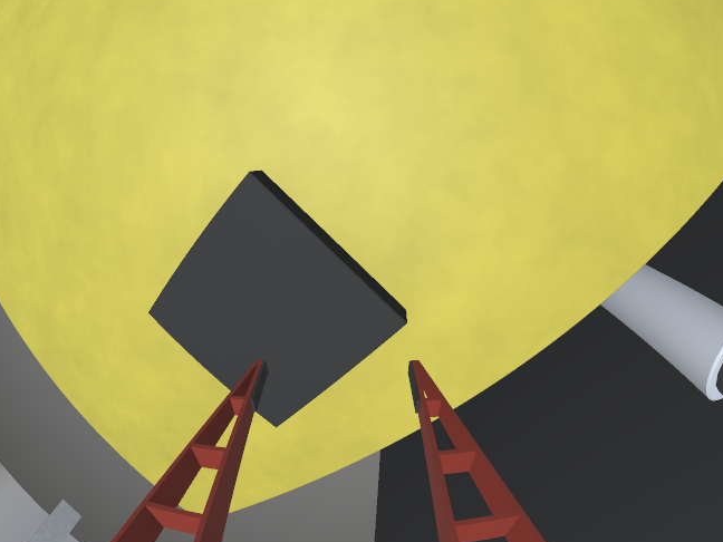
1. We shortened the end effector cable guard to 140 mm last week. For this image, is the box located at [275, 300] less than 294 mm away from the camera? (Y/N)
Y
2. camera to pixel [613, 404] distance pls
Pixel [613, 404] has a depth from the camera of 465 mm.
